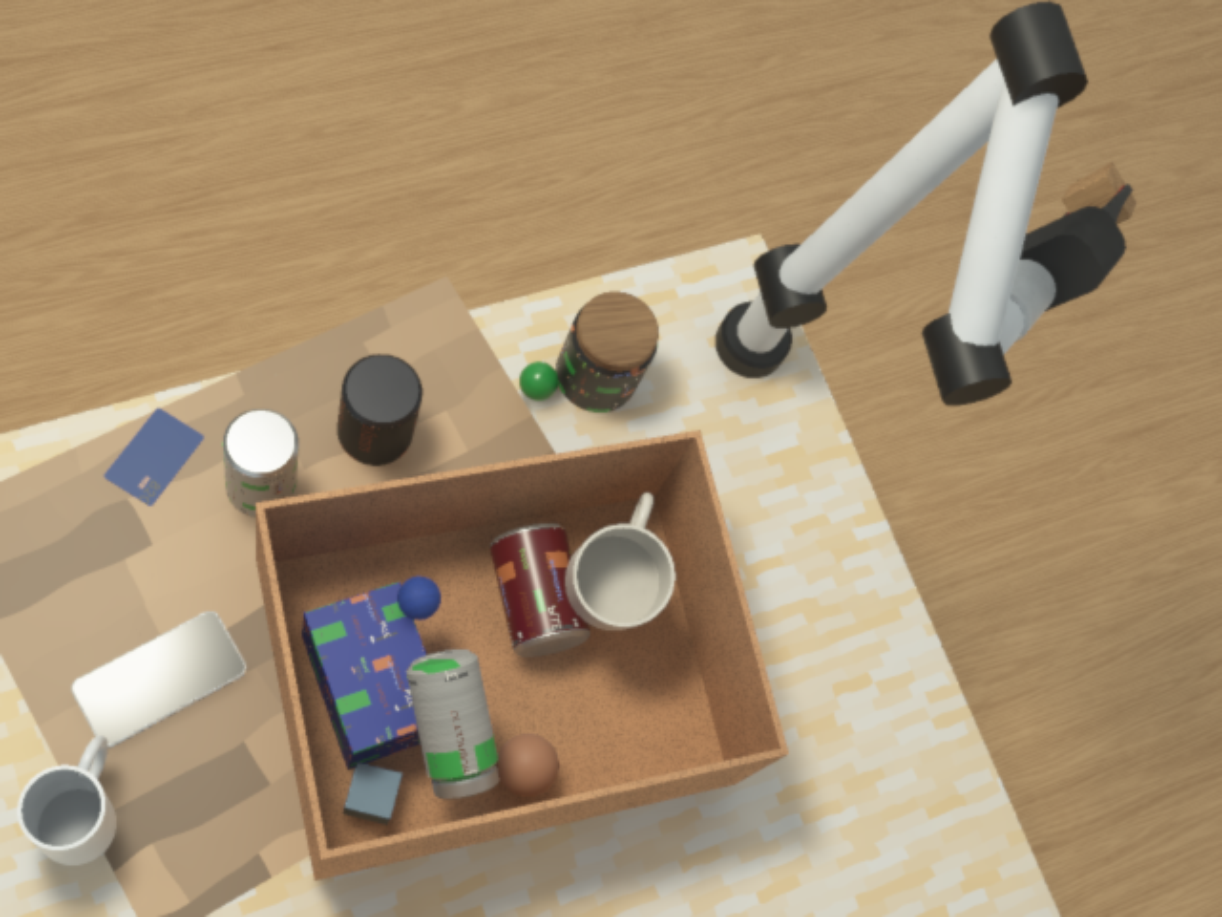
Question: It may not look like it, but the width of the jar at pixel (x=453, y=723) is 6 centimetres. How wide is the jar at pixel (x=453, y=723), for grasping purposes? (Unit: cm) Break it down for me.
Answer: Real span = 6.0 cm (given)
So the width is 6.0 cm.
